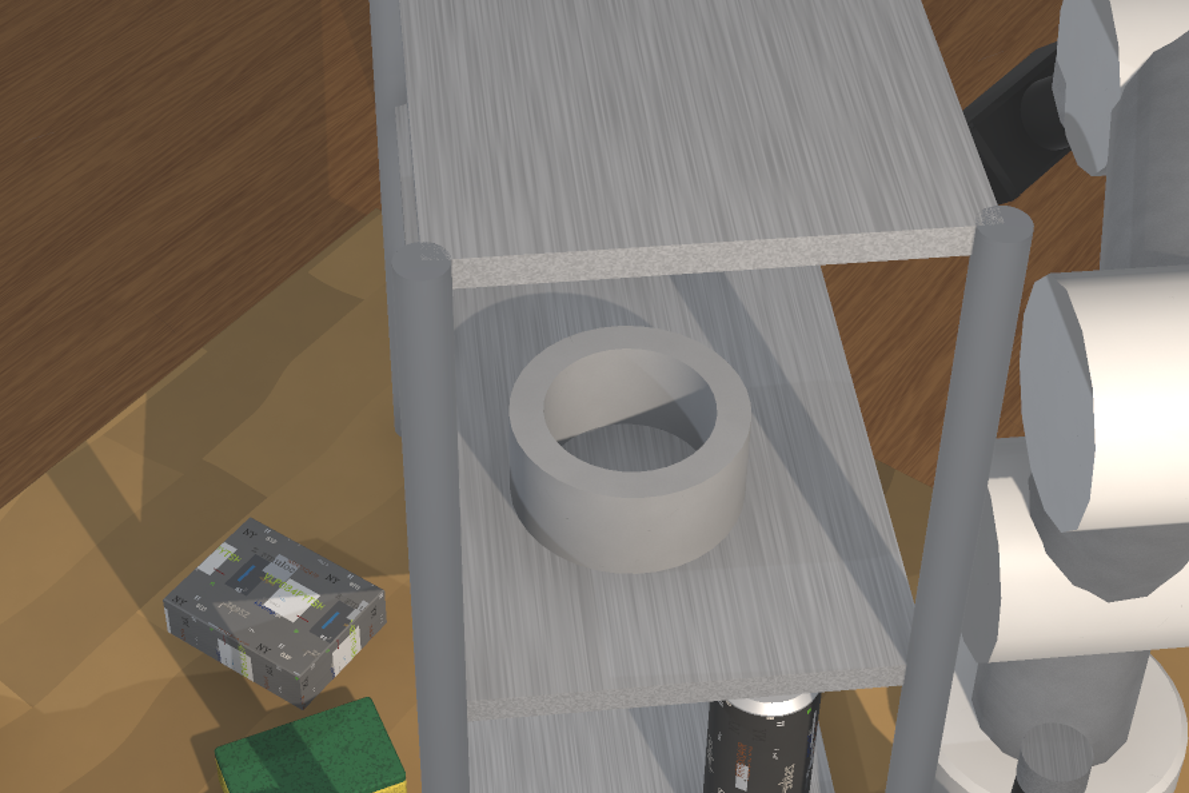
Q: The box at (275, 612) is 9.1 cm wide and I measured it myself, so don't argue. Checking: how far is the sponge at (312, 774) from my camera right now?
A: The camera is 108 cm from the sponge at (312, 774).
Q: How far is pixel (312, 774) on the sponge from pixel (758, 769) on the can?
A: I get 21.4 cm.
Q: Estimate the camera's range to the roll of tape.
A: That's 88.2 cm.
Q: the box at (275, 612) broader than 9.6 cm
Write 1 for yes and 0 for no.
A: 0
